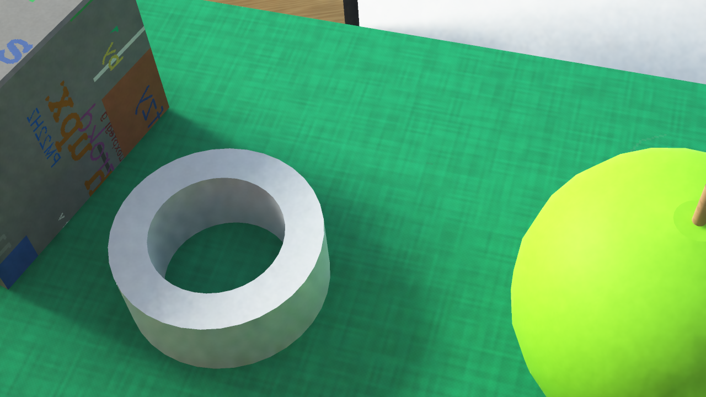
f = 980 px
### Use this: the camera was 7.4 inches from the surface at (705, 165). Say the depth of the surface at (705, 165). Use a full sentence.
Seen from the camera, the surface at (705, 165) lies at a depth of 7.4 inches.

